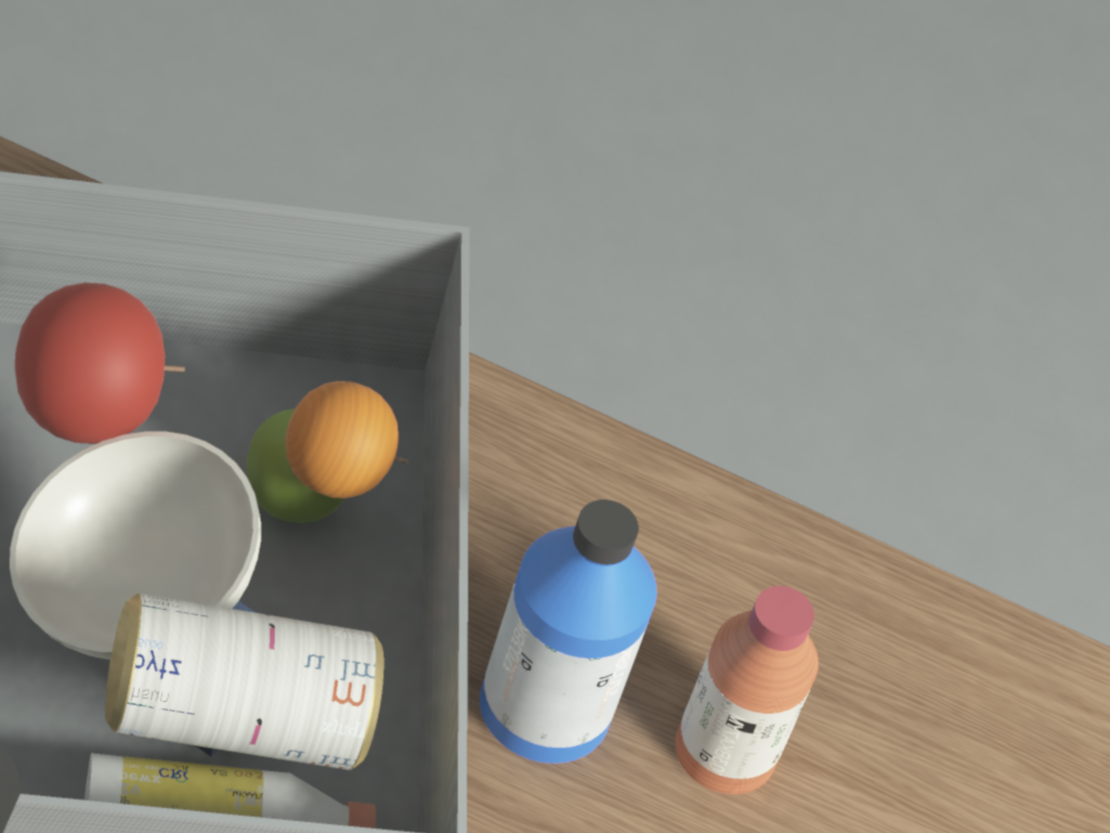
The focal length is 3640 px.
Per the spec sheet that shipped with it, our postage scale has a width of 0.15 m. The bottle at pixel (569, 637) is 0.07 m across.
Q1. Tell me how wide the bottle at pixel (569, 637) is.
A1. 0.07 m

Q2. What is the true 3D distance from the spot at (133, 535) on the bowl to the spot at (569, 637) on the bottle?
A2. 0.24 m

